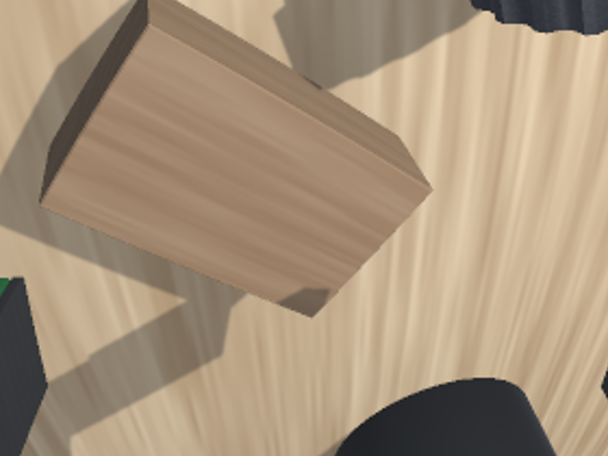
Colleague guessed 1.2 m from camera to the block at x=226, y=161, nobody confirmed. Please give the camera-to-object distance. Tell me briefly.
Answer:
It's 0.12 m away.
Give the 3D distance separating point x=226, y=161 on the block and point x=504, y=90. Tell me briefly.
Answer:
Just about 0.073 m.
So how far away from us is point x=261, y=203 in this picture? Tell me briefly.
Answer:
Depth: 0.128 m.
